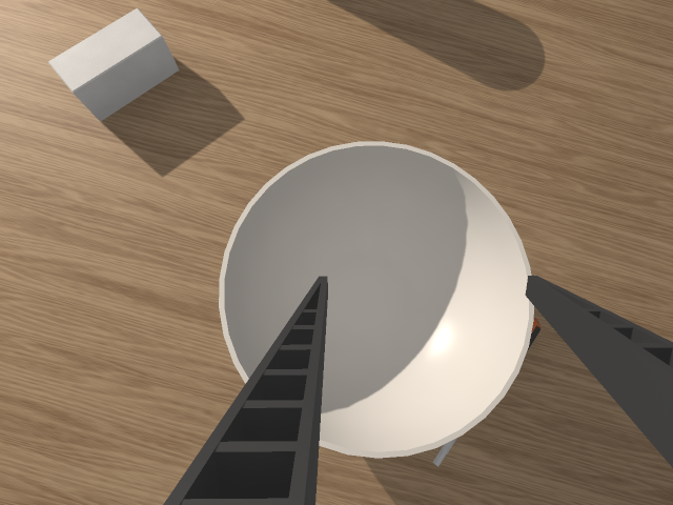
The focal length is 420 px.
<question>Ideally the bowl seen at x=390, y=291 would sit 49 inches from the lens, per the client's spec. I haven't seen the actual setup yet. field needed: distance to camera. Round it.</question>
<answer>12 inches.</answer>
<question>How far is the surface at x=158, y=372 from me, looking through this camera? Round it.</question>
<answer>12 inches.</answer>
